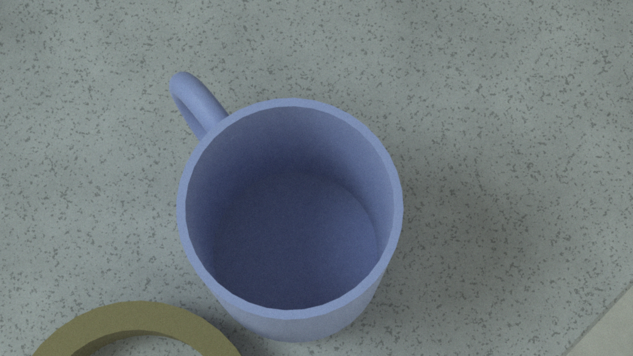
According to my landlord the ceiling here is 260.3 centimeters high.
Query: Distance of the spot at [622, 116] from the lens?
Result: approximately 41.6 centimeters
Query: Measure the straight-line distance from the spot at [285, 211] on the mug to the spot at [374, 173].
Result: approximately 7.1 centimeters
